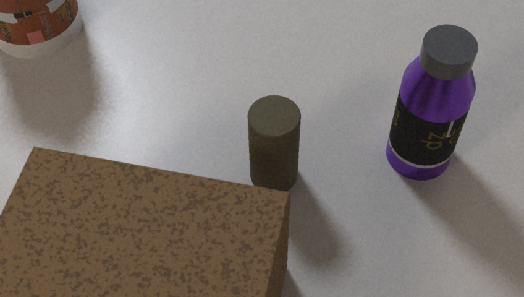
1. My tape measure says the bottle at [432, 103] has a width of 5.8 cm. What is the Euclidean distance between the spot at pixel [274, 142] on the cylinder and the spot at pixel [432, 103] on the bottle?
13 cm.
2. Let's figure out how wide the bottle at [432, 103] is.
5.8 cm.
